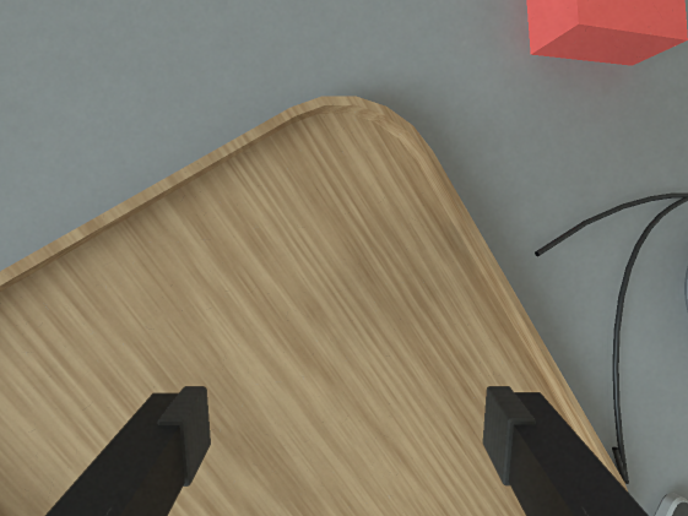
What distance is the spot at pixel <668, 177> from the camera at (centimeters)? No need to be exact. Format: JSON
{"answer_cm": 26}
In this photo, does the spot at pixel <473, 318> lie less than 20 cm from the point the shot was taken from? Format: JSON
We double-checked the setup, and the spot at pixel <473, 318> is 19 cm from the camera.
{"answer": true}
